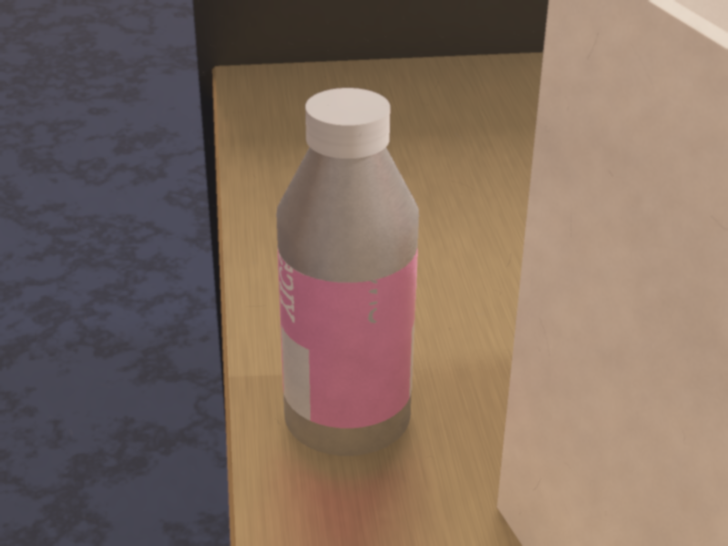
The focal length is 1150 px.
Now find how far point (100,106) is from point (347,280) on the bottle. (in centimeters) 186.4 centimetres
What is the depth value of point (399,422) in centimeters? 47.1 centimetres
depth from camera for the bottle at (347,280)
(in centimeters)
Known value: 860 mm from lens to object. 86 centimetres
